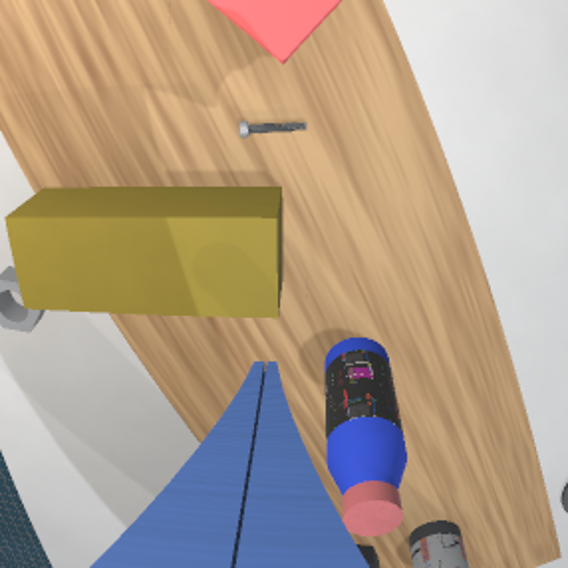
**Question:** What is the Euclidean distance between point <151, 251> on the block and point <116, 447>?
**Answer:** approx 21.9 cm

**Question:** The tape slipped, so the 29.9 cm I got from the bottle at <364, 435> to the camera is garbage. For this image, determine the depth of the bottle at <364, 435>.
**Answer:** I'd say 28.5 cm.

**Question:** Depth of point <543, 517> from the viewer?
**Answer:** The camera is 45.7 cm from point <543, 517>.

